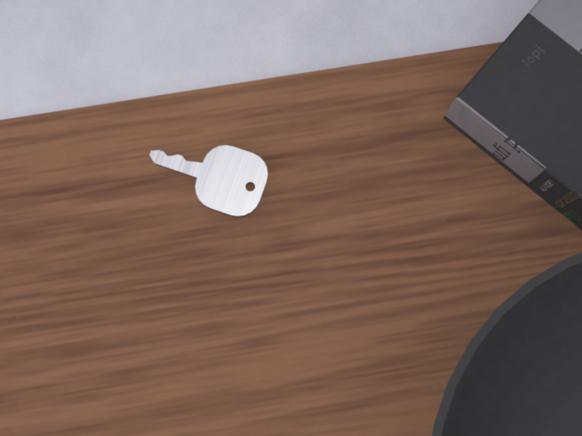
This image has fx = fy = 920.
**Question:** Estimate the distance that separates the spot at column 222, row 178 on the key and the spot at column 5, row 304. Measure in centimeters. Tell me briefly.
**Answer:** ~9.9 cm

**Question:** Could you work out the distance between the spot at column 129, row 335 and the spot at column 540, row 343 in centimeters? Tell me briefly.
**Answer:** Straight line: 15.7 cm.

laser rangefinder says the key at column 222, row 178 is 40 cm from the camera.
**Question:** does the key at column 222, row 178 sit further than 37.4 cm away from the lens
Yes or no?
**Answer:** yes

